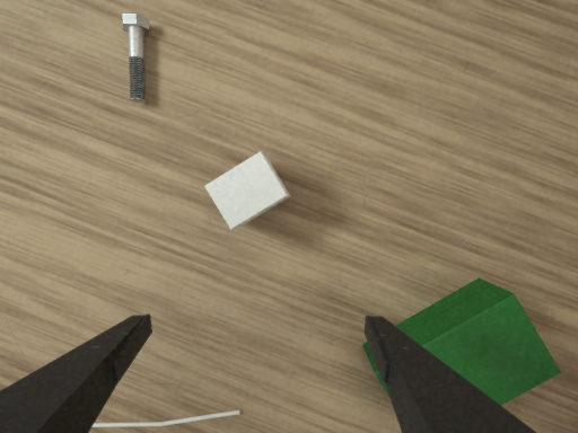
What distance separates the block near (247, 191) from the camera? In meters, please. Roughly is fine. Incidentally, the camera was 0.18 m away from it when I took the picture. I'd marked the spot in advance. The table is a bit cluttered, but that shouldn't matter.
0.18 m

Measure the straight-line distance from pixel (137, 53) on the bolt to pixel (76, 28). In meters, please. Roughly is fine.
Roughly 0.06 m

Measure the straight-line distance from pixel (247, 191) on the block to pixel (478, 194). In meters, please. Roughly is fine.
Roughly 0.16 m

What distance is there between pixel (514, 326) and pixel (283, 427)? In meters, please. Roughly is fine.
Roughly 0.18 m

